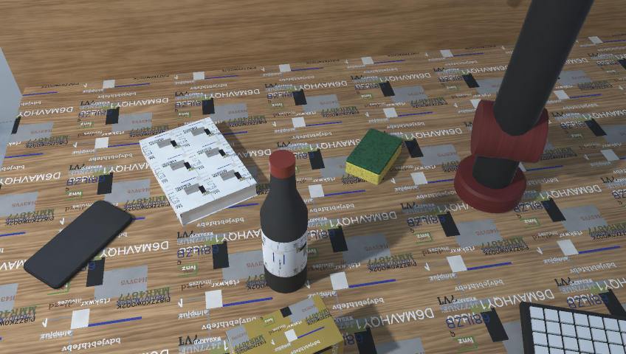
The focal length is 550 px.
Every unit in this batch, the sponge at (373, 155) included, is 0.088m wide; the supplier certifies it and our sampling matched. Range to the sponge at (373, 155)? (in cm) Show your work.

Actual span = 8.8 cm, as given
Endpoints: (358, 144), (390, 167)
Apparent span = √((390 − 358)² + (167 − 144)²) = 39 px
Depth = focal length × actual span / apparent span = 550 × 8.8 / 39 = 124.1 cm
